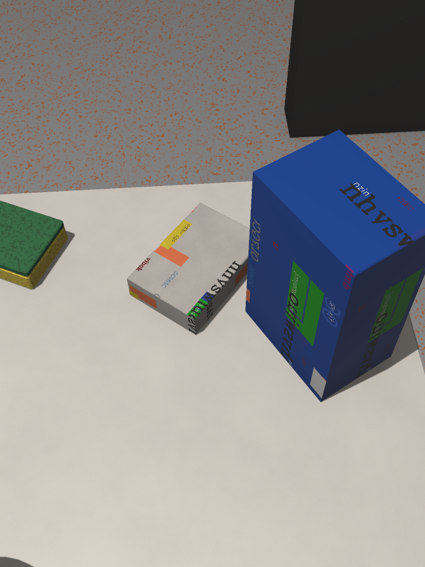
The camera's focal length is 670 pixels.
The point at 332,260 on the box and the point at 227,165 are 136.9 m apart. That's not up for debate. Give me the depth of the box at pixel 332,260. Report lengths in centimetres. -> 37.7 centimeters.
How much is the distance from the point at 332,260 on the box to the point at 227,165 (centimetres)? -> About 136.9 centimeters, going by the photo. Is 136.9 m a typo?
